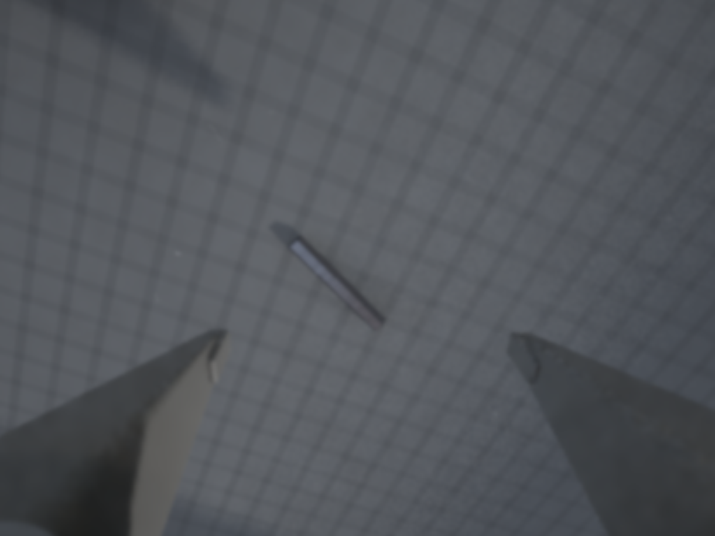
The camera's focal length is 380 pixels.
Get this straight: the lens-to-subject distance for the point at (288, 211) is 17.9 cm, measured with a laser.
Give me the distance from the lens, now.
17.9 cm

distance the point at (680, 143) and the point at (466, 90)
10 cm

